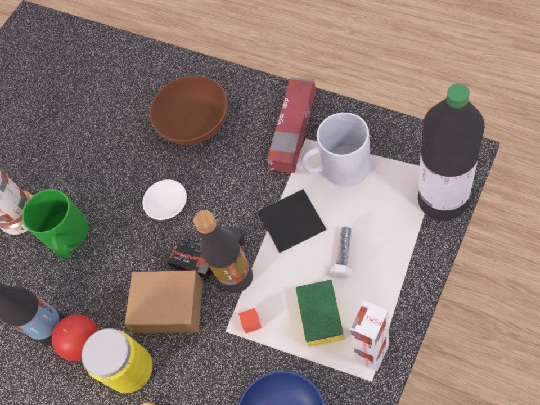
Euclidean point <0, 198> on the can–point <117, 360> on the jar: 39.6 centimetres.
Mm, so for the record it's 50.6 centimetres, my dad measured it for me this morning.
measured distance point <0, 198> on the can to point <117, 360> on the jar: 50.6 centimetres.
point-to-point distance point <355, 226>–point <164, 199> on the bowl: 46.9 centimetres.
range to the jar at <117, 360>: 128.4 centimetres.
